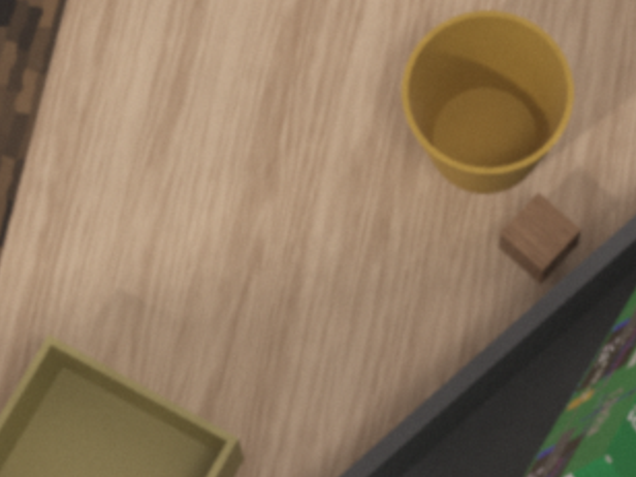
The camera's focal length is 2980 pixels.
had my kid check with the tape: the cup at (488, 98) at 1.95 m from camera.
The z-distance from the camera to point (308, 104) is 1.96 m.
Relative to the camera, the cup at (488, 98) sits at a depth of 1.95 m.
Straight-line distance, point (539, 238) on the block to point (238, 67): 0.24 m.
